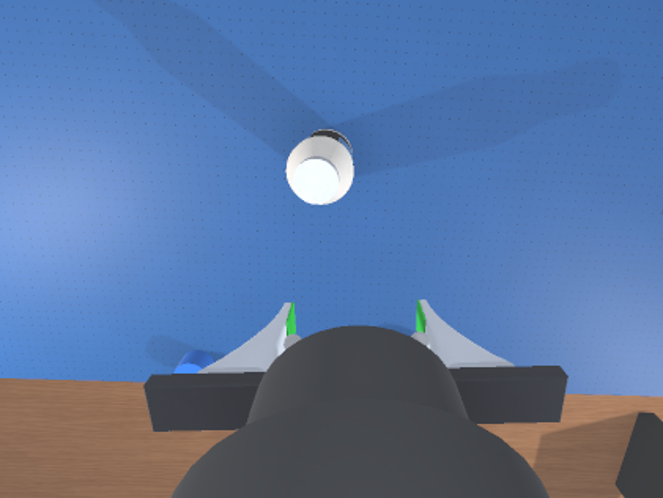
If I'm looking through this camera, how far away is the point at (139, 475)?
1414 millimetres.
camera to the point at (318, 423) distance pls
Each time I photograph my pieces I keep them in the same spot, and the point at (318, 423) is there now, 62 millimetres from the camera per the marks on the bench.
62 millimetres.
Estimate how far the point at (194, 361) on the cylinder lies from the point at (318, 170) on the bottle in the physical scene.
286 millimetres.
